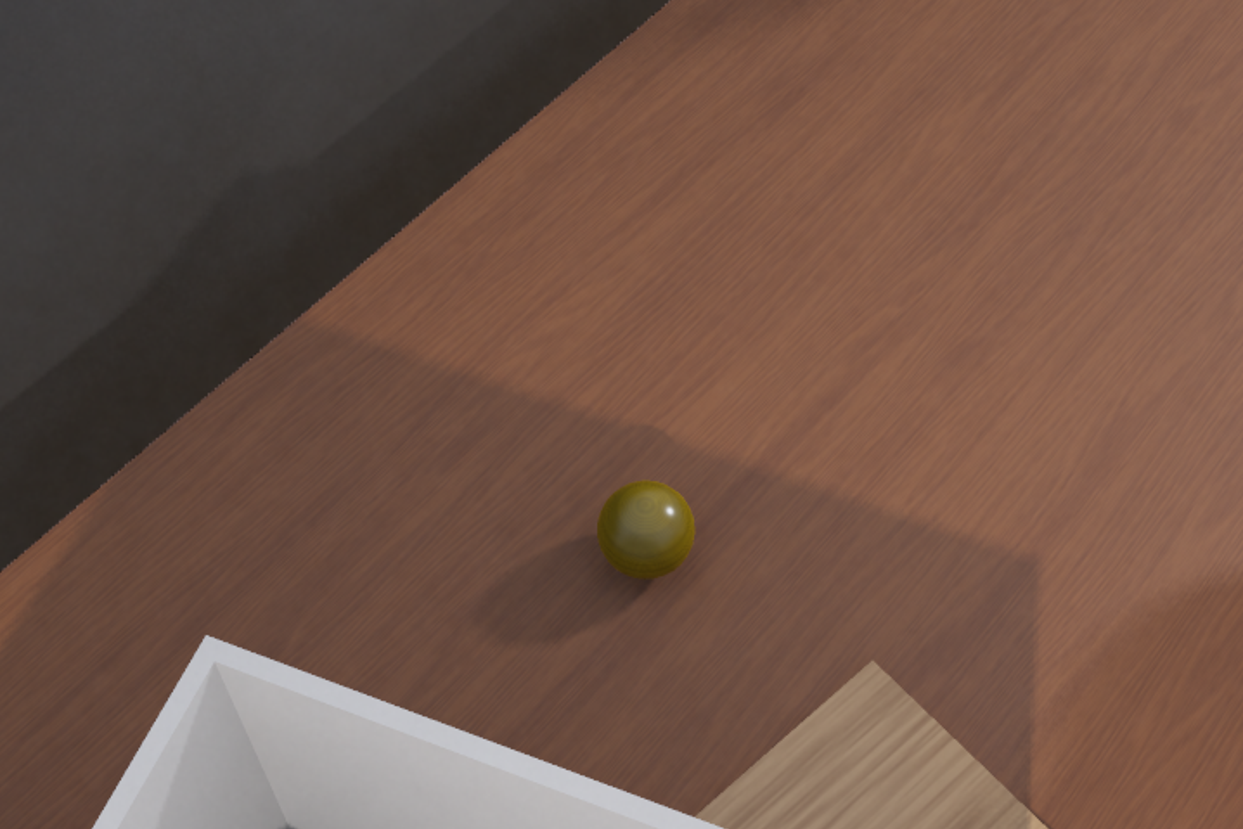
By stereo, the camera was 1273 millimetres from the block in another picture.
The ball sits 768 millimetres from the camera.
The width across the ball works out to 41 millimetres.
